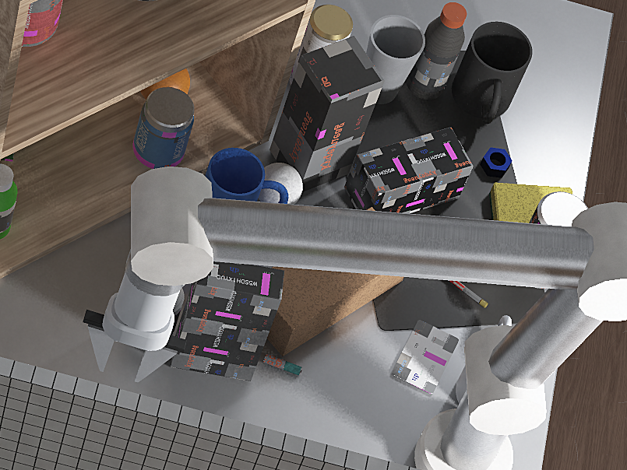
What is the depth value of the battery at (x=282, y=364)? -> Relative to the camera, the battery at (x=282, y=364) sits at a depth of 305 cm.
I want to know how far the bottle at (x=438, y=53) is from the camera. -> The depth of the bottle at (x=438, y=53) is 323 cm.
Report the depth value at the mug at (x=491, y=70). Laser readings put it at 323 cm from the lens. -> The distance between the lens and the mug at (x=491, y=70) is 323 cm.
